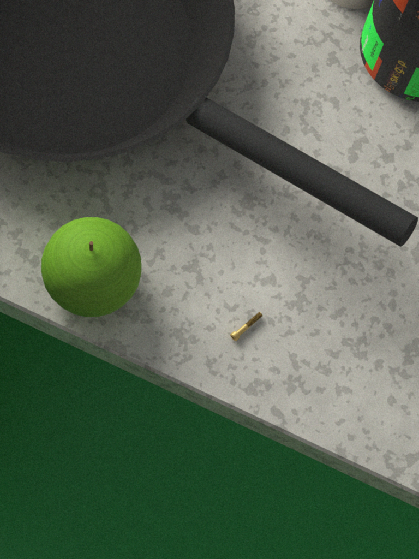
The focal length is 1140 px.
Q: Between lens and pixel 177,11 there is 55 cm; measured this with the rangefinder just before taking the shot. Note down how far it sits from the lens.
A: 55 cm
